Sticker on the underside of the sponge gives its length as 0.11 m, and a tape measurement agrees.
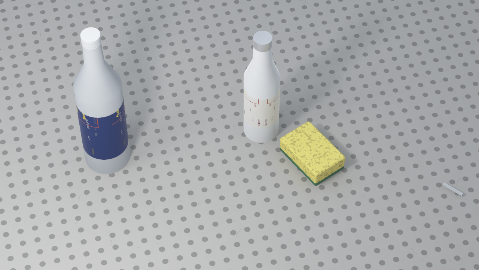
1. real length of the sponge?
0.11 m
